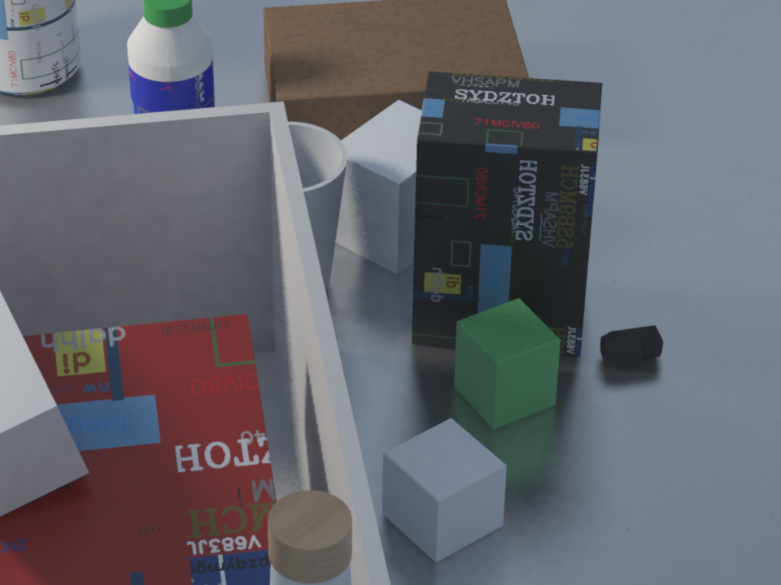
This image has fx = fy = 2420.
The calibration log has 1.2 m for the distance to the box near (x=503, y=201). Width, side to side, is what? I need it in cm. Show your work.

Depth ≈ 120.0 cm (from the question)
Edge pixels: (415, 207), (591, 219)
Size in pixels = √((591 - 415)² + (219 - 207)²) = 176 px
Real size = depth × size in pixels / focal length = 120.0 × 176 / 2420 = 8.7 cm
